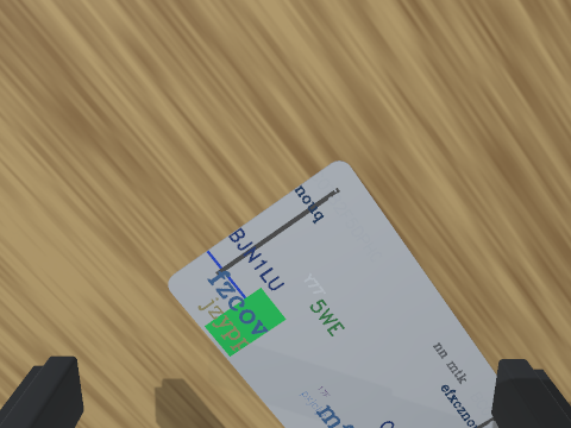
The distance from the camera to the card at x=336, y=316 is 138 mm.
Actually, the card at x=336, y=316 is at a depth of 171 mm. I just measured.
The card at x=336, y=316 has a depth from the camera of 171 mm.
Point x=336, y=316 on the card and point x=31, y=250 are 96 mm apart.
